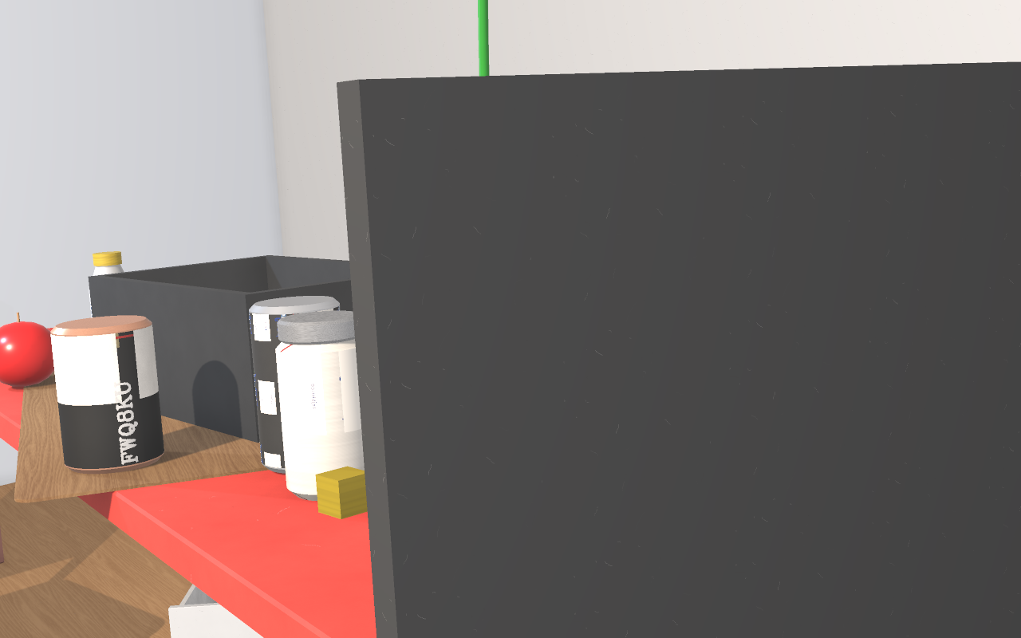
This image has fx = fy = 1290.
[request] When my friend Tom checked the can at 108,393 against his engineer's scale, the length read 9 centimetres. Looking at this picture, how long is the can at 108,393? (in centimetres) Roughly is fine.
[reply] No need to estimate: it's 9 centimetres.
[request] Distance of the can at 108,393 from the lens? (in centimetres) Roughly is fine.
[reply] 73 centimetres.
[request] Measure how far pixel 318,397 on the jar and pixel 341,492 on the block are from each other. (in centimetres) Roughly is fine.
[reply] Straight line: 5 centimetres.
